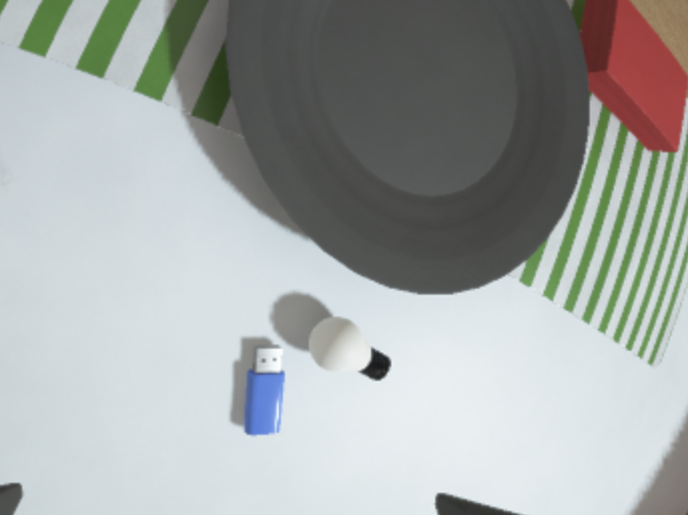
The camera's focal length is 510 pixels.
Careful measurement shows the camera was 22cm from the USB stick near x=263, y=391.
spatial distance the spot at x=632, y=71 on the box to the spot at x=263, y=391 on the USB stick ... 29.1cm
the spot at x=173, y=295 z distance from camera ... 20.4cm
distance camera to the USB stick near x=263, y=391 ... 22cm
